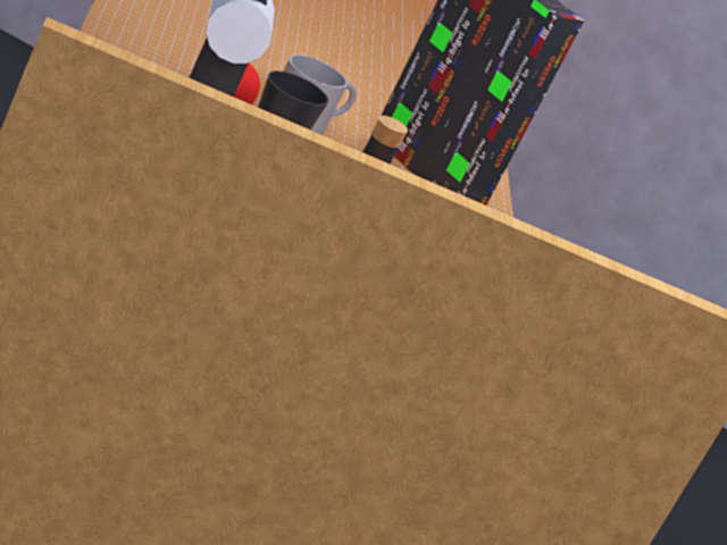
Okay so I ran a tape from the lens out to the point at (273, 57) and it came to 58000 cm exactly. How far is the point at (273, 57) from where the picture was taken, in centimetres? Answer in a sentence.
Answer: Roughly 280 cm. The 58000 cm figure must have the wrong number or unit.
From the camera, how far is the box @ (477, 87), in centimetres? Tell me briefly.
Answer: Maybe 256 cm.
